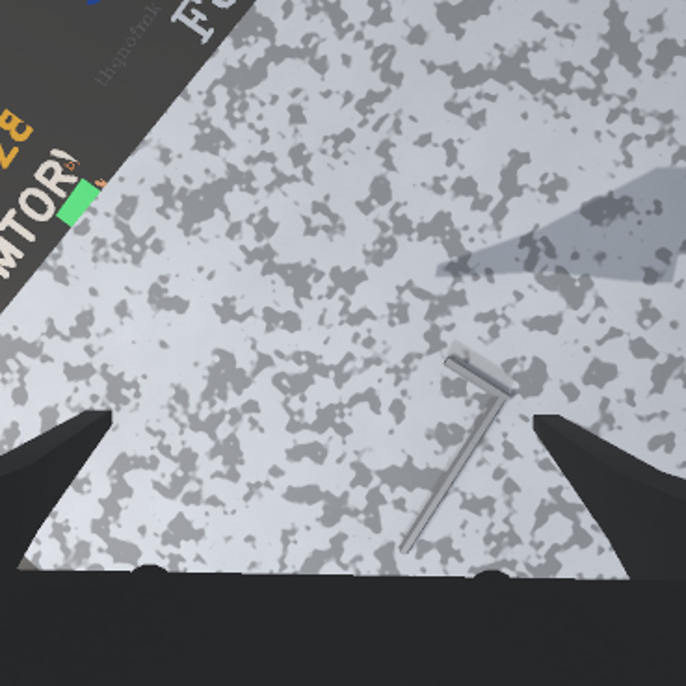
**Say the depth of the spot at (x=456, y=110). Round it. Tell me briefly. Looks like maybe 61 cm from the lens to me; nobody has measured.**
Approximately 24 cm.

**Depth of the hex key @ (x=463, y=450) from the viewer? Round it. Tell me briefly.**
Depth: 24 cm.

